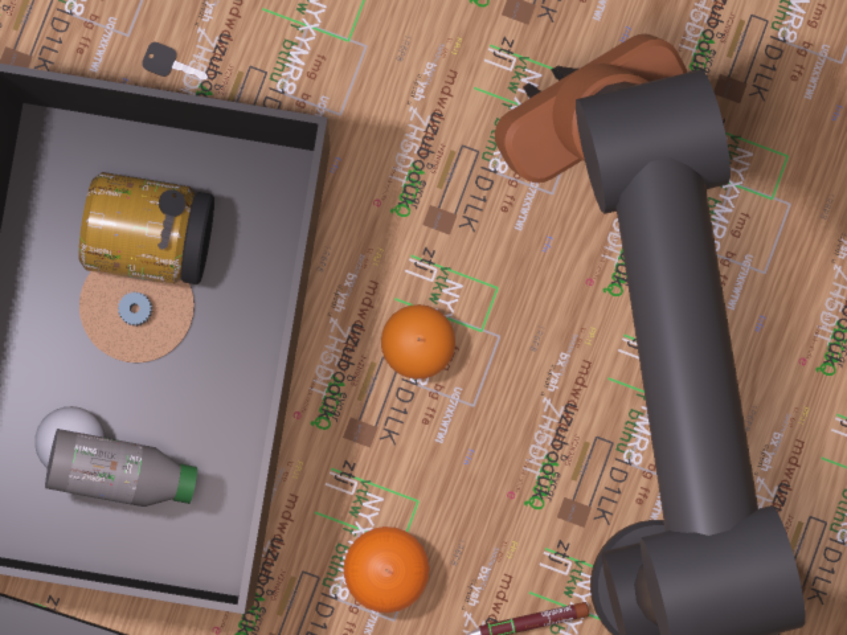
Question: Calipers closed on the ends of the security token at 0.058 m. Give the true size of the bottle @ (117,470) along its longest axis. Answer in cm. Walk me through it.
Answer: Distance ~ 210.7 cm
Edges: (49, 458), (193, 485)
Size in the image = sqrt((193 - 49)**2 + (485 - 458)**2) = 147 px
Focal length ~ 2700 px
Actual size = distance * size in the image / focal length = 210.7 * 147 / 2700 = 11.5 cm
